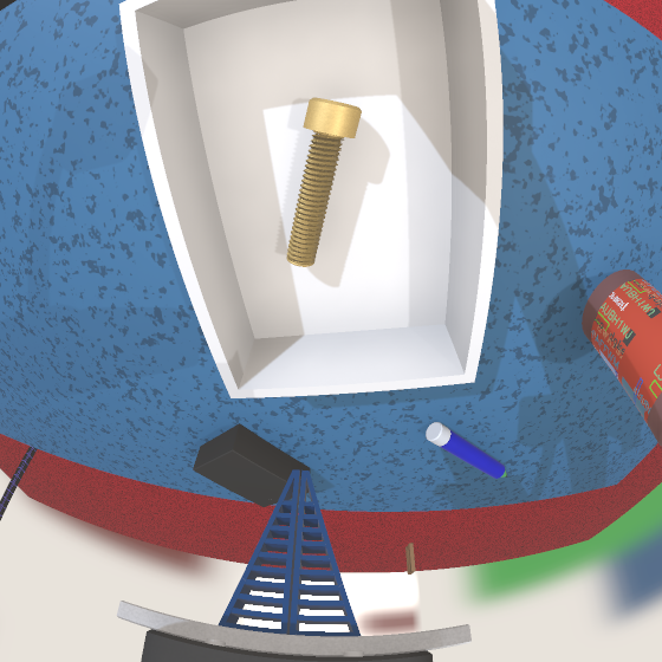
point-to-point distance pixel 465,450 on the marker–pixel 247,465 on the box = 8 in
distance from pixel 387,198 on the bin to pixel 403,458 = 10 in
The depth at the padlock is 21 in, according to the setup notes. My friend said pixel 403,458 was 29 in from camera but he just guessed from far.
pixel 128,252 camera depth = 8 in
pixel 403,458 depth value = 12 in
